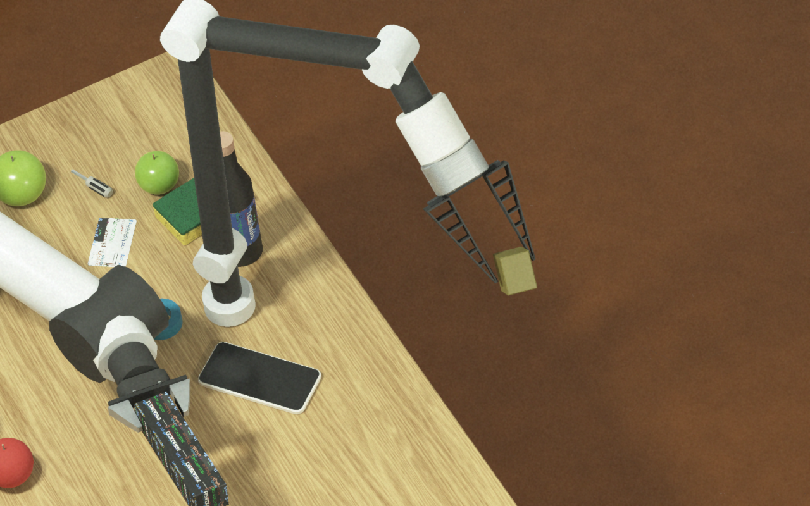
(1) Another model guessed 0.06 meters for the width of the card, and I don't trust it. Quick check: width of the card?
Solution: 0.05 meters
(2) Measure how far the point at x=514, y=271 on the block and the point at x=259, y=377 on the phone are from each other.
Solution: 0.45 meters
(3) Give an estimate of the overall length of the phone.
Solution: 0.15 meters
